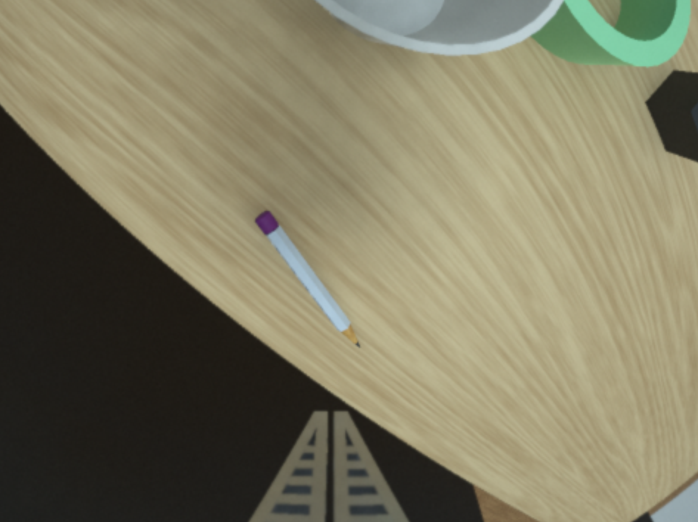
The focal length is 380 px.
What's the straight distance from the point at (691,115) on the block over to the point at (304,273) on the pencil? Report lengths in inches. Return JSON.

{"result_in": 9.6}

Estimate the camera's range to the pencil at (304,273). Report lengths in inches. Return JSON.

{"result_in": 8.1}

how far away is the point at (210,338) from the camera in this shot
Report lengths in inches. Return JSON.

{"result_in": 20.8}

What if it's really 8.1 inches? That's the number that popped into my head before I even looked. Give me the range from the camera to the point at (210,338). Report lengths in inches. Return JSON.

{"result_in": 20.8}

